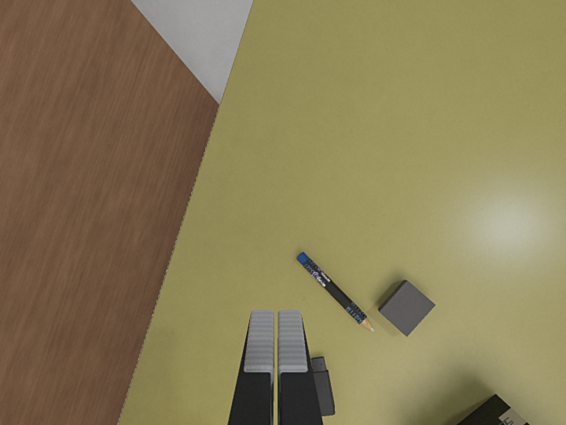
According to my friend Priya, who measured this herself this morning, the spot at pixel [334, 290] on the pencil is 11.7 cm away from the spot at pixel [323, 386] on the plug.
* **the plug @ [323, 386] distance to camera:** 44.2 cm.
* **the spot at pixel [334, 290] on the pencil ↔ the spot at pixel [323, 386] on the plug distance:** 11.7 cm.
